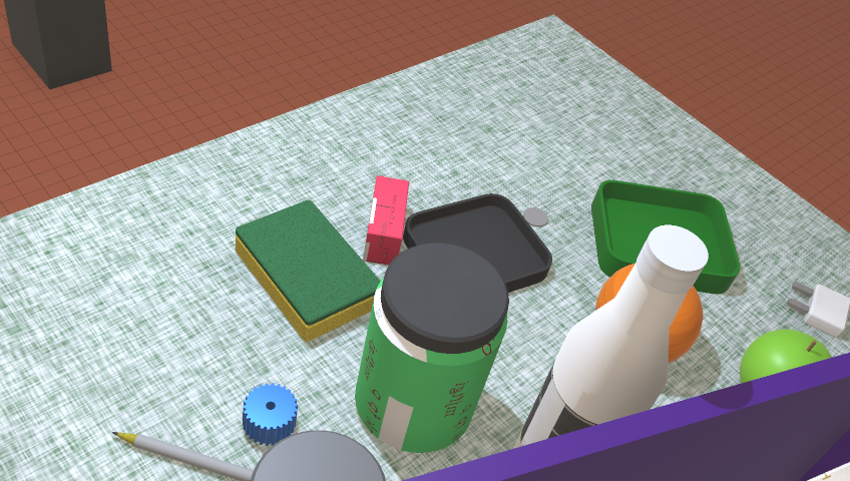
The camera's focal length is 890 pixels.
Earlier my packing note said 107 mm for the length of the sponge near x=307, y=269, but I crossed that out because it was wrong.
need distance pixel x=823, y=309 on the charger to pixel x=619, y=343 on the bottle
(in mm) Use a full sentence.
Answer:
As the crow flies, pixel x=823, y=309 on the charger to pixel x=619, y=343 on the bottle is 350 millimetres.
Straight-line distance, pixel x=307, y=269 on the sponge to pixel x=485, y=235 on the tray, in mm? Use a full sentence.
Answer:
Measured in 3D, the distance from pixel x=307, y=269 on the sponge to pixel x=485, y=235 on the tray is 164 millimetres.
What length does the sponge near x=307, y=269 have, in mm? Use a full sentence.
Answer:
The true length of the sponge near x=307, y=269, not its pixel size, is 106 millimetres.
